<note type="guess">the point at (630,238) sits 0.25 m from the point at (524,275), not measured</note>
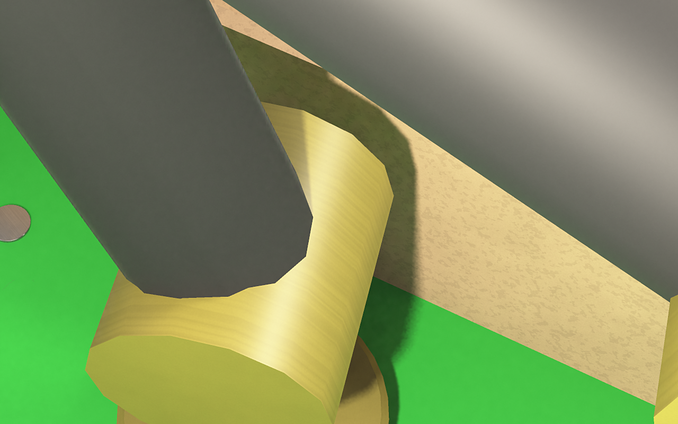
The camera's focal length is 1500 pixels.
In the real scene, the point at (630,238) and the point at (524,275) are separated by 0.408 m, point to point.
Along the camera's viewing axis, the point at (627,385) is 0.787 m out.
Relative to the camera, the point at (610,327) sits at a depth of 0.75 m.
